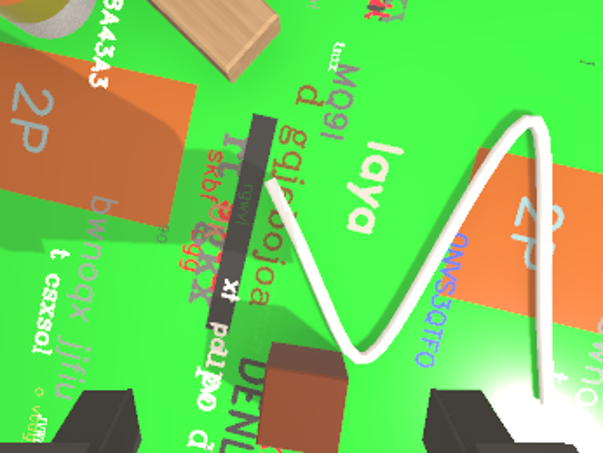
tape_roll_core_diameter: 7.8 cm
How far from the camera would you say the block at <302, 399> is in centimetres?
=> 15 cm
